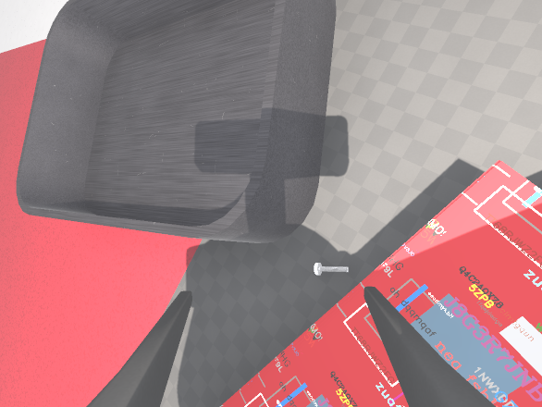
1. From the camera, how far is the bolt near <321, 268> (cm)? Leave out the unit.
18.8
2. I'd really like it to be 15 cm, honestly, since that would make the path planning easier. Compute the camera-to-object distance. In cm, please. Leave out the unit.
18.8
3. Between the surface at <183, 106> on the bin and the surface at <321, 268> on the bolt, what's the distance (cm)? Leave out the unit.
18.1
